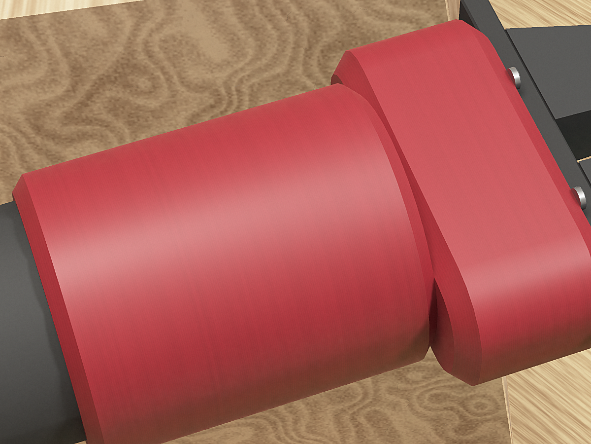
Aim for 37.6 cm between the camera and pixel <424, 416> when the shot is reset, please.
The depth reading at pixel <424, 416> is 58.2 cm.
